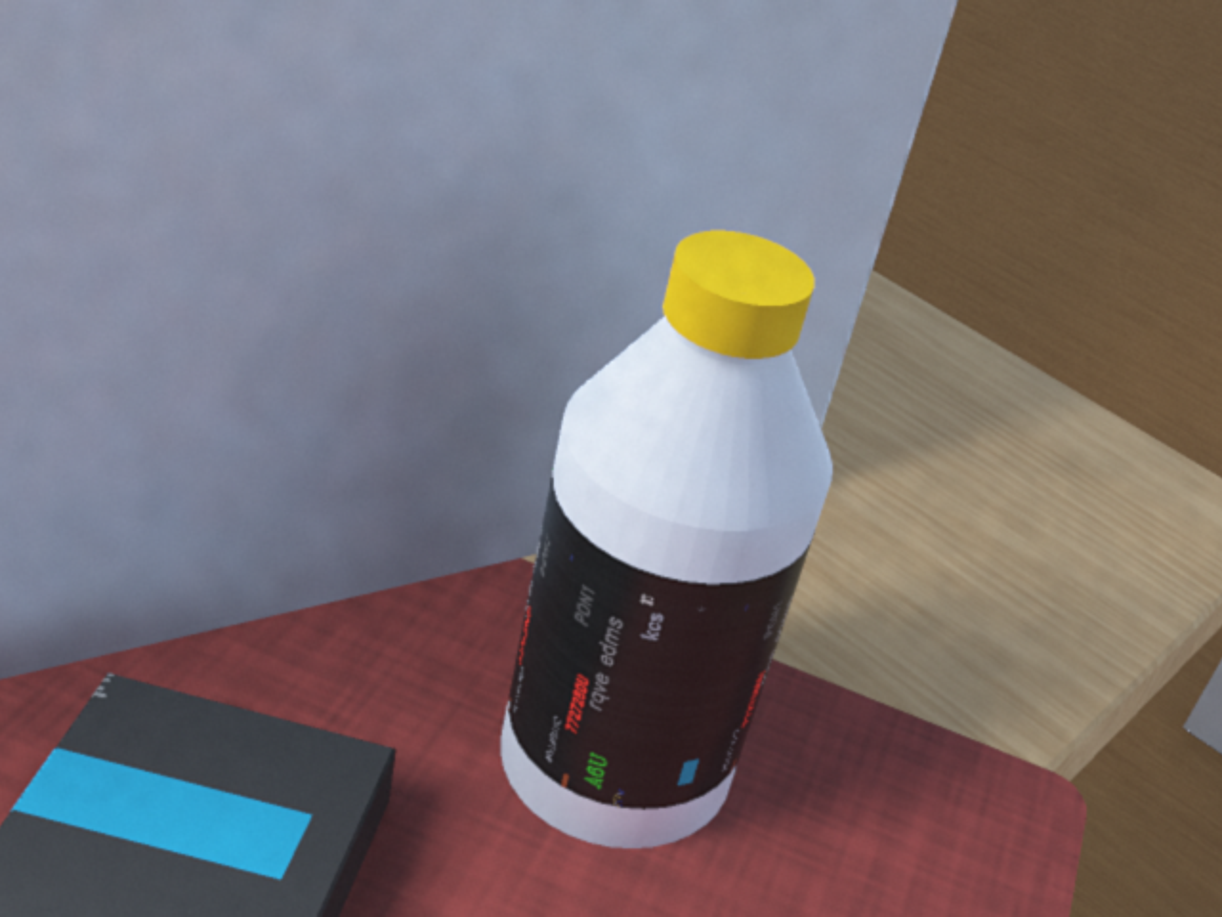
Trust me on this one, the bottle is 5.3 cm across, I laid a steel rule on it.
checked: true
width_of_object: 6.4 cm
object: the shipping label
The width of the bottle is 5.3 cm.
